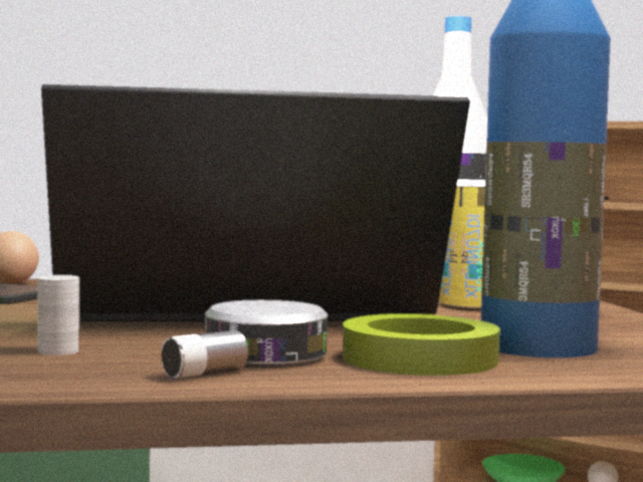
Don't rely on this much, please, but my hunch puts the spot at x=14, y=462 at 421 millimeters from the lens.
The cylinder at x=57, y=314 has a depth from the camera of 724 millimeters.
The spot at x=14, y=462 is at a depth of 2317 millimeters.
